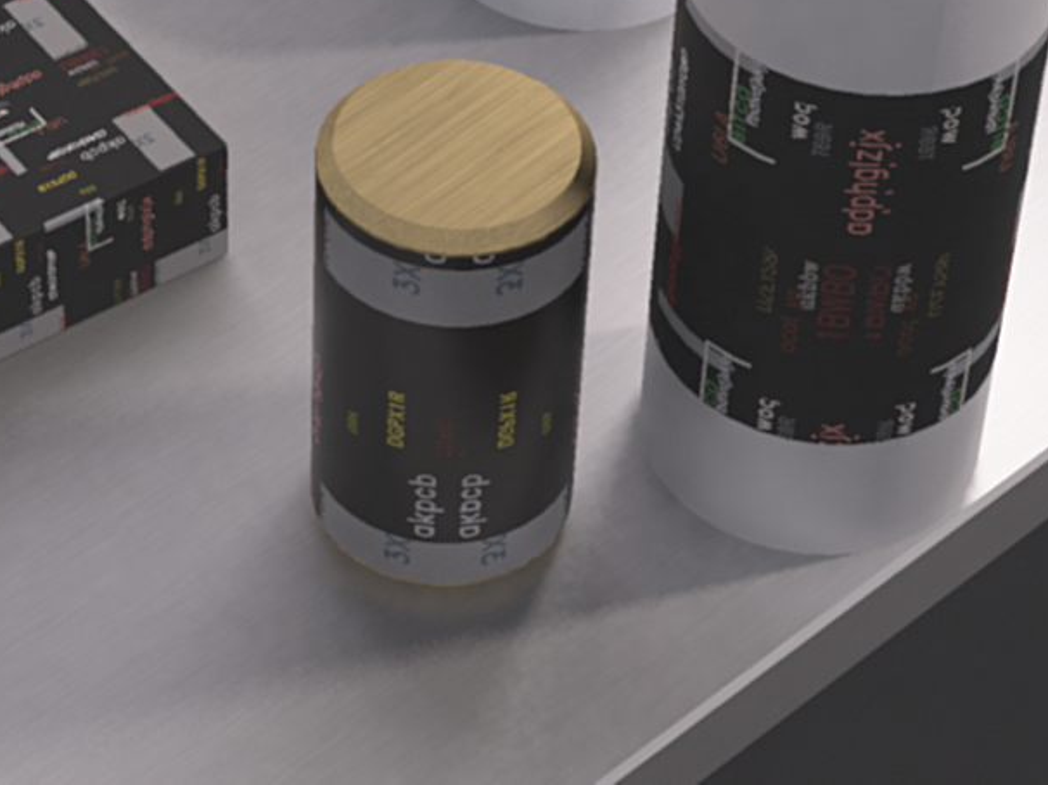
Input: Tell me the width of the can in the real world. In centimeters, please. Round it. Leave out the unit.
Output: 6
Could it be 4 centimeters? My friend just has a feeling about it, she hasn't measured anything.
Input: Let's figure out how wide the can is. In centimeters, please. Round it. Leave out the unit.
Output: 6
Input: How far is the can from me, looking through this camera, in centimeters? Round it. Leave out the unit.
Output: 94
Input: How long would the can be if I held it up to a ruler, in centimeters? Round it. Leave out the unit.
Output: 13
